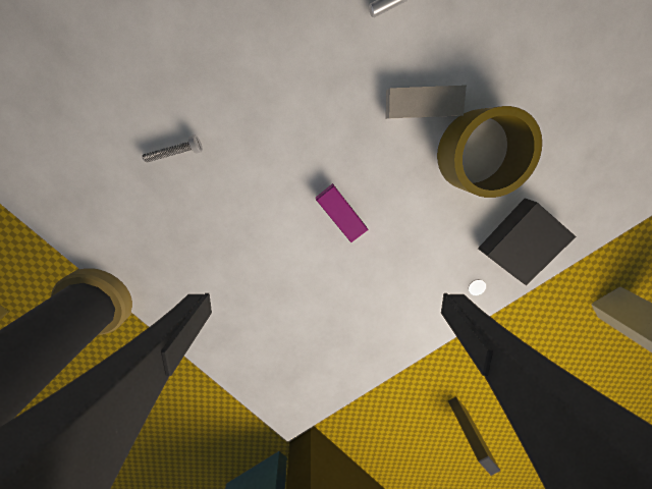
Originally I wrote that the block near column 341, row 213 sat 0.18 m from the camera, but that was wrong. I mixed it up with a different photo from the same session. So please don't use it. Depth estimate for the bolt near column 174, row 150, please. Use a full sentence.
Relative to the camera, the bolt near column 174, row 150 sits at a depth of 0.342 m.
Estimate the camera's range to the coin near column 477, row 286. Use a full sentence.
The camera depth at the coin near column 477, row 286 is 0.433 m.
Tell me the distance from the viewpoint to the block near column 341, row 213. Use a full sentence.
The z-distance from the camera to the block near column 341, row 213 is 0.371 m.
